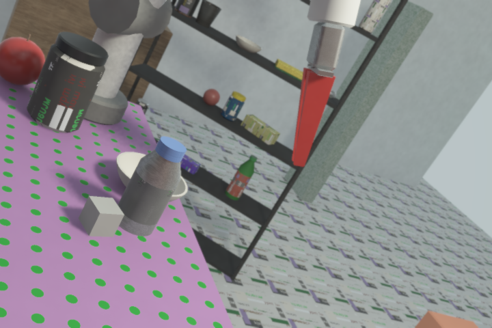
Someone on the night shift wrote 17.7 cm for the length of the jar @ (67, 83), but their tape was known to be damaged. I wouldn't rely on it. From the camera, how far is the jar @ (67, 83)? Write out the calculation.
True size ≈ 12.7 cm
Endpoints: (47, 128), (86, 38)
Size in the image = sqrt((86 - 47)^2 + (128 - 38)^2) = 98 px
Focal length ≈ 560 px
Depth = focal length * true size / size in the image = 560 * 12.7 / 98 = 72.6 cm
